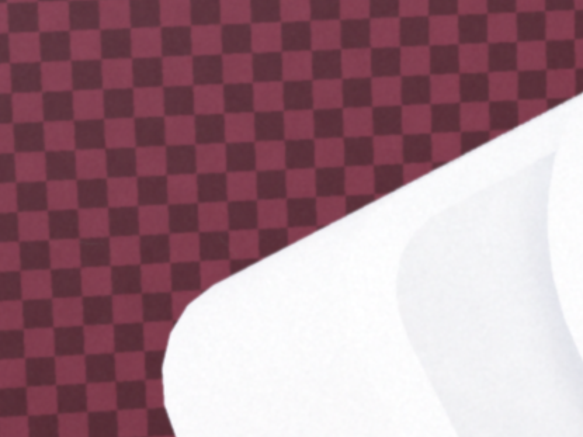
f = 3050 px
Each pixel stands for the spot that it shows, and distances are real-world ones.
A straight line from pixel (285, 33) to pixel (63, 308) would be 44.1 cm long.
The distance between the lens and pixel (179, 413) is 33.9 cm.
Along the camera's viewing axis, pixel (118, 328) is 383.3 cm out.
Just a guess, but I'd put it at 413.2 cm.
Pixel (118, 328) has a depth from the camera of 383.3 cm.
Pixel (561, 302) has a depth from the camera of 31.4 cm.
